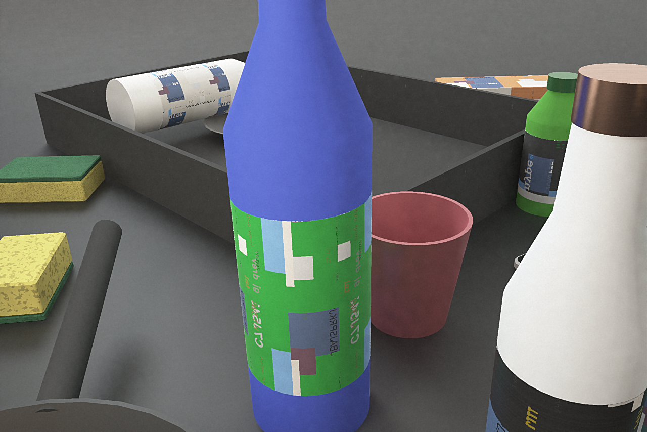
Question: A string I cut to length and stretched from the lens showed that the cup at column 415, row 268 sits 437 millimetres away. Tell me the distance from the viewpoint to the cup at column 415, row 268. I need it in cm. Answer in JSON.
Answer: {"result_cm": 43.7}

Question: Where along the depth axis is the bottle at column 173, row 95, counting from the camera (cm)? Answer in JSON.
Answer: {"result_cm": 85.2}

